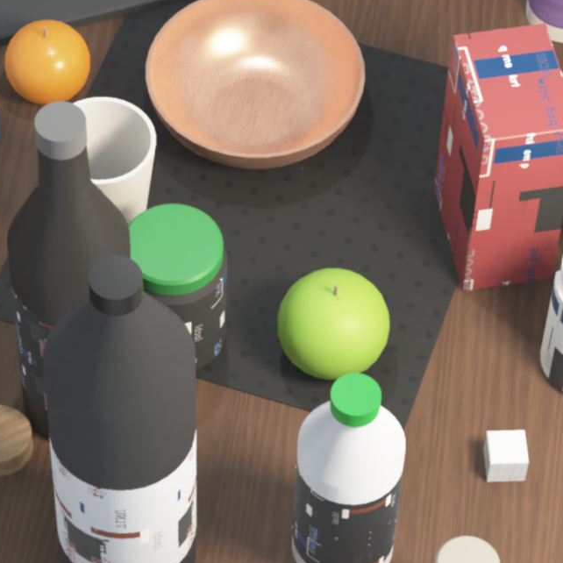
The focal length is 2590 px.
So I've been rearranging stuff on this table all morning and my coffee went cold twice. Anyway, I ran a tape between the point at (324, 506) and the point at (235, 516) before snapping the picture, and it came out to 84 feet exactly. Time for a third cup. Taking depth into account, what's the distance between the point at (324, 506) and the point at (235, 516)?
It looks closer to 0.4 feet, so I'd double-check that 84 feet.
